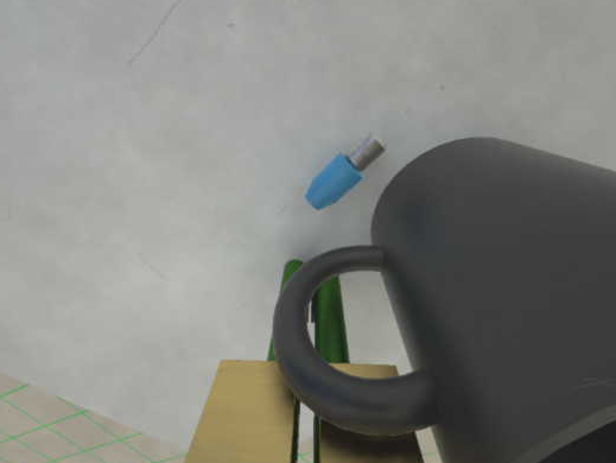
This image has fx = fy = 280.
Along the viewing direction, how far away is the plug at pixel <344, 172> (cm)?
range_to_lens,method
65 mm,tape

6.5

